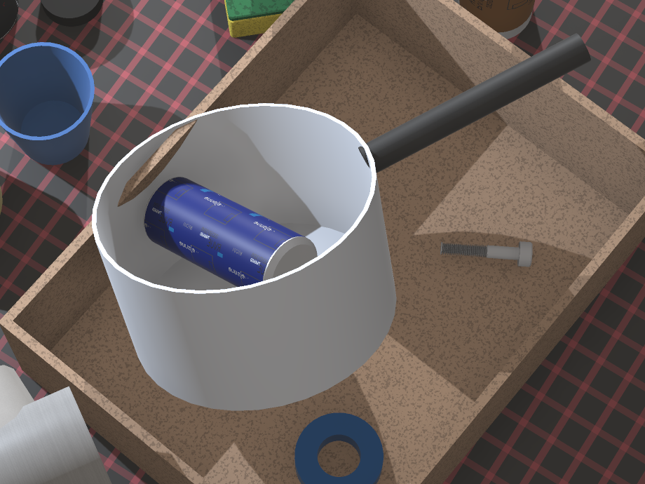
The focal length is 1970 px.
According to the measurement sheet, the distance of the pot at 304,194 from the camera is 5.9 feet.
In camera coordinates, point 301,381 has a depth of 5.4 feet.
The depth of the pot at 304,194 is 5.9 feet.
